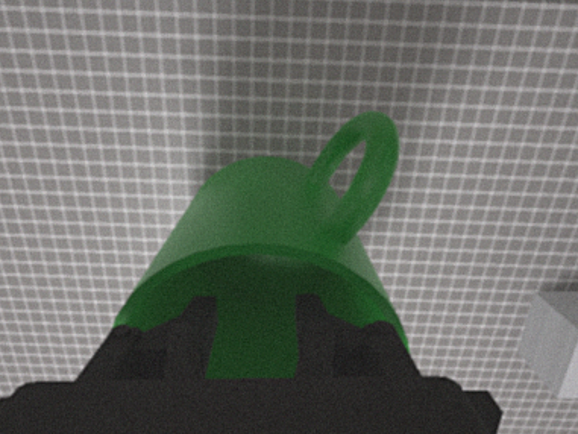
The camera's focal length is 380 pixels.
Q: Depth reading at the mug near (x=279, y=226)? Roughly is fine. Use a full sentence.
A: In camera coordinates, the mug near (x=279, y=226) has a depth of 10 cm.
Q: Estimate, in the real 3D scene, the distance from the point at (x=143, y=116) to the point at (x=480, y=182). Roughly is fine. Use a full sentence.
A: Measured point to point, the point at (x=143, y=116) and the point at (x=480, y=182) are 17 cm apart.
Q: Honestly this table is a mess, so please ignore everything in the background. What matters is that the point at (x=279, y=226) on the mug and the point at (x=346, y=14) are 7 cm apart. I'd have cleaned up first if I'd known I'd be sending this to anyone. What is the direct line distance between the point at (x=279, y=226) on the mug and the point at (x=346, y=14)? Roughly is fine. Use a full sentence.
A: From the point at (x=279, y=226) on the mug to the point at (x=346, y=14) it is 7 cm.
